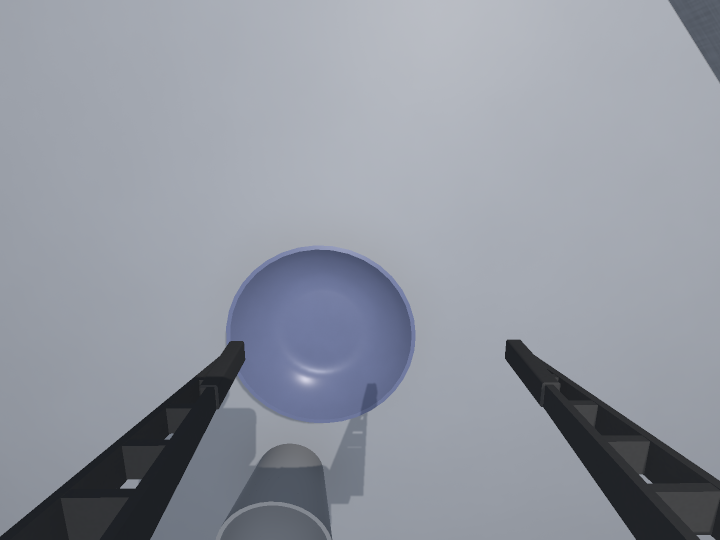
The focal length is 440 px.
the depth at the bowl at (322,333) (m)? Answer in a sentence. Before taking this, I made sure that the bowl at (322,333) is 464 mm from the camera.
You said it's 0.464 m.
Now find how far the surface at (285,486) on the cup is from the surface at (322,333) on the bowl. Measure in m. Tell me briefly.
Straight line: 0.148 m.
